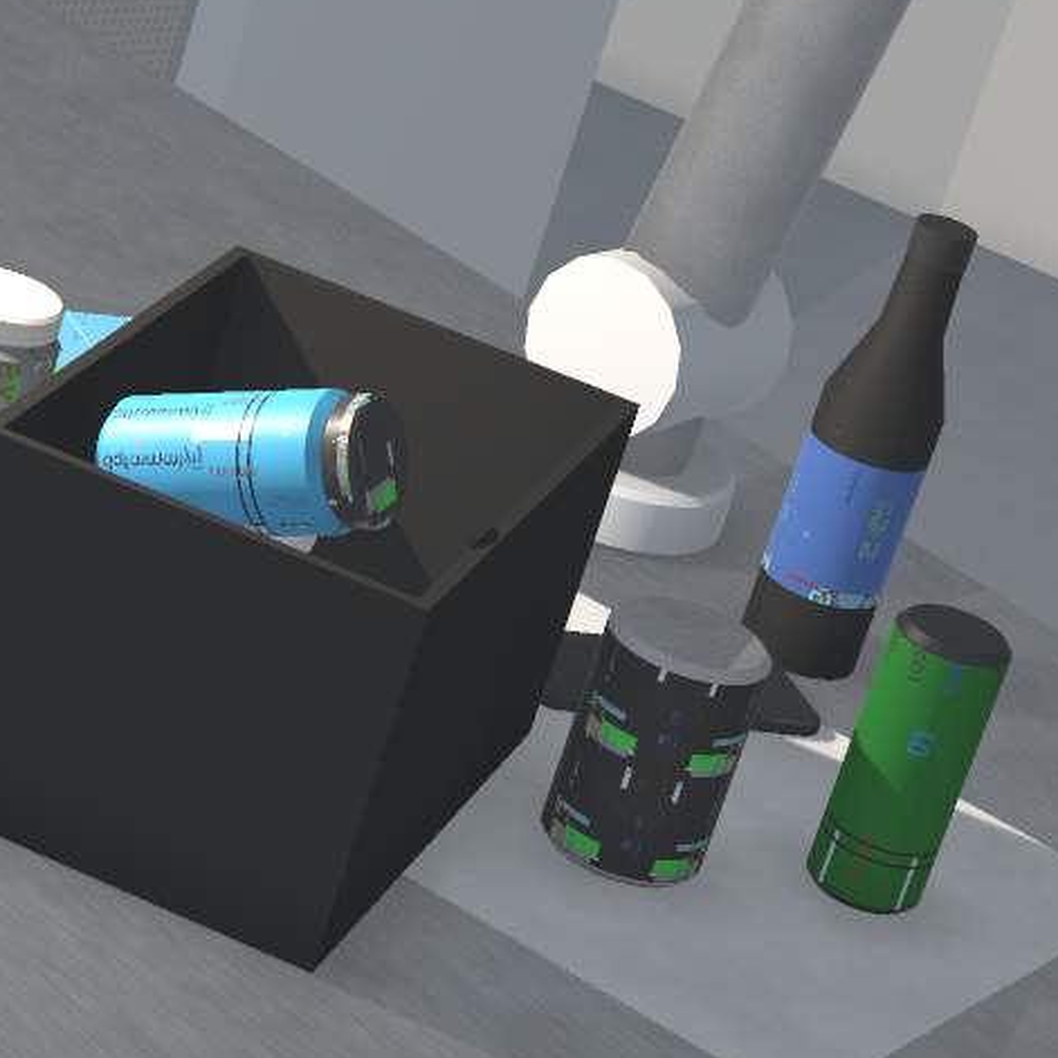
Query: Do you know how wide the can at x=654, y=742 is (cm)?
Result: 7 centimeters
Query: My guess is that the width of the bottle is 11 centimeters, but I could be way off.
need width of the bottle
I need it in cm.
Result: 6 centimeters
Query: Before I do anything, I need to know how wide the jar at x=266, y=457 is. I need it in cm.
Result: 6 centimeters
